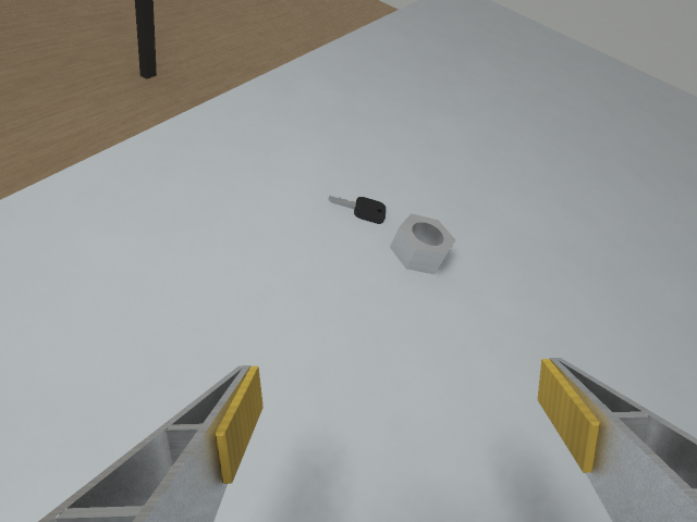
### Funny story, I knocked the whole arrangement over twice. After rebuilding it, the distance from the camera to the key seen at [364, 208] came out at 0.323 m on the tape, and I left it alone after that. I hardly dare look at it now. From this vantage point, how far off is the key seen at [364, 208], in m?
0.323 m

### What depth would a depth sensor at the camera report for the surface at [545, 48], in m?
approx. 0.994 m

